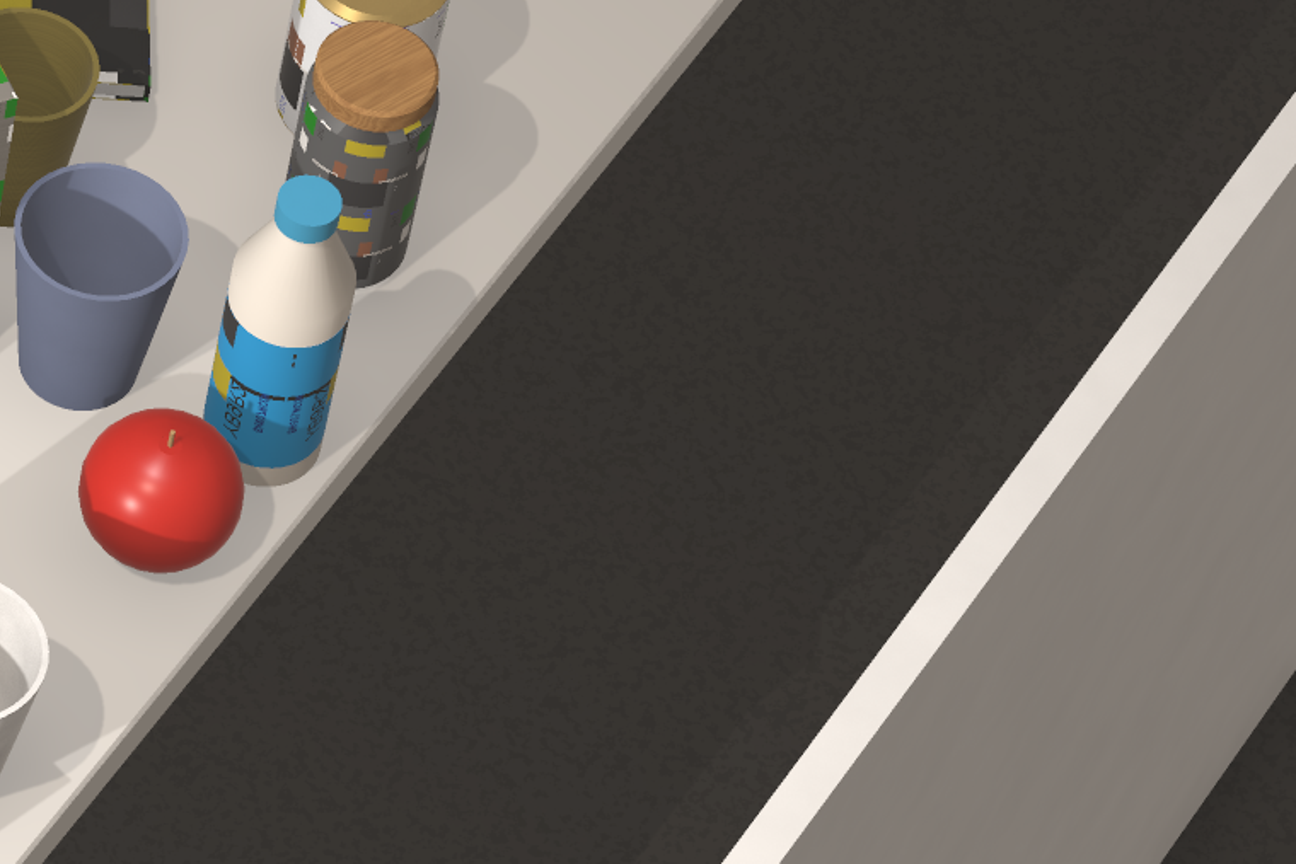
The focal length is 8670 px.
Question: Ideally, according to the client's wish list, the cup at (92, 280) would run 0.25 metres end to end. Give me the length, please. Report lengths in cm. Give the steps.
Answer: Distance from the camera ≈ 409.6 cm
Opposite edges: (99, 164), (106, 406)
Size in pixels = √((106 - 99)² + (406 - 164)²) = 242 px
True size = distance from the camera × size in pixels / focal length = 409.6 × 242 / 8670 = 11.4 cm
